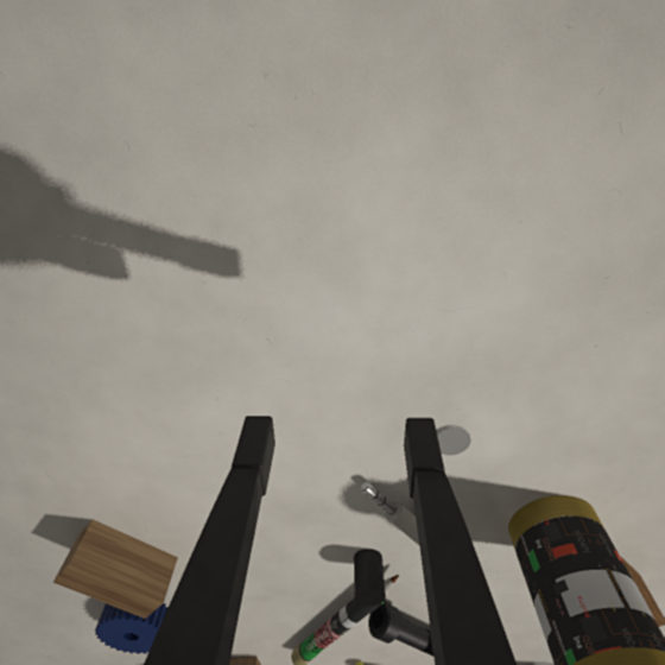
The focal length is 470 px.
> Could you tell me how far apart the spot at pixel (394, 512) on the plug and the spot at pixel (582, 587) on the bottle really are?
Approximately 10.5 cm
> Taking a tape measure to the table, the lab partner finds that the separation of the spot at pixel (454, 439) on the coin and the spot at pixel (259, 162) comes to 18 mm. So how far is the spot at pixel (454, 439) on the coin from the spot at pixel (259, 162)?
I think there's been a mix-up: it looks like 18 cm, not 18 mm.
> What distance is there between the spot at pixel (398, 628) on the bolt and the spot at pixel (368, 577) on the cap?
Approximately 7 cm
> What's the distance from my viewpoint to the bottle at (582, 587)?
Approximately 24.6 cm
